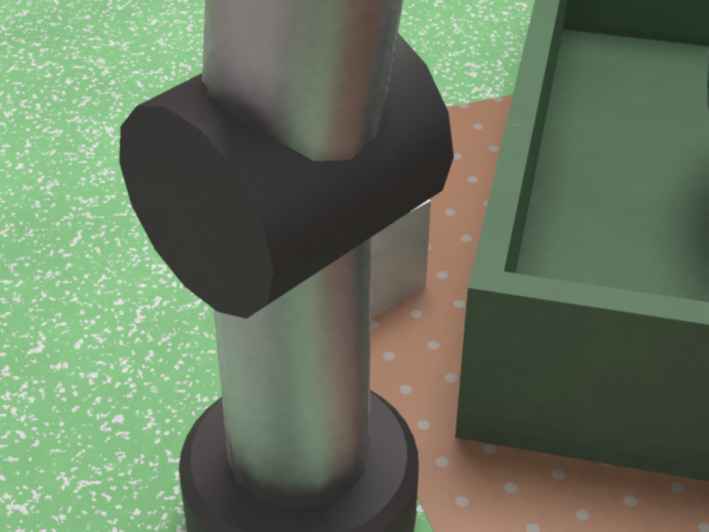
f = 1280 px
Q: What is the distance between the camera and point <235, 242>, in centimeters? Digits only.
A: 31.3
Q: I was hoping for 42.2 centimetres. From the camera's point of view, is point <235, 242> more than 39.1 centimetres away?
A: No
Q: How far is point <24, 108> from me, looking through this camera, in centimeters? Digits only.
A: 62.7
